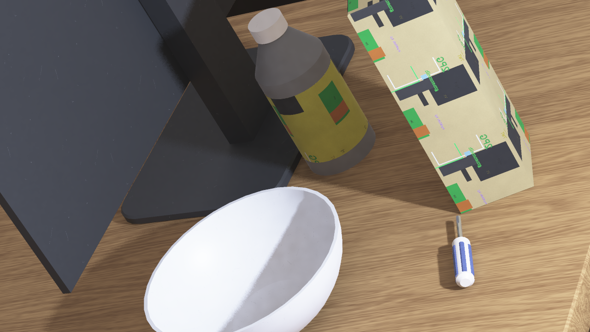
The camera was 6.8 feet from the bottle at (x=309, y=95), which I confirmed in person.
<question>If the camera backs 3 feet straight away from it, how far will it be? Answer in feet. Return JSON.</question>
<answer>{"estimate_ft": 9.8}</answer>
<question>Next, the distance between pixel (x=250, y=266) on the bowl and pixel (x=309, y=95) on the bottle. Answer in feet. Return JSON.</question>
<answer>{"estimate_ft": 0.5}</answer>
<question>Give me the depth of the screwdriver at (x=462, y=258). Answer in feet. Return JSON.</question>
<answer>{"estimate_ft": 6.3}</answer>
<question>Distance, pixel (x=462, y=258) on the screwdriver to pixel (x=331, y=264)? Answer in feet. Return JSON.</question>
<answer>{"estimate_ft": 0.3}</answer>
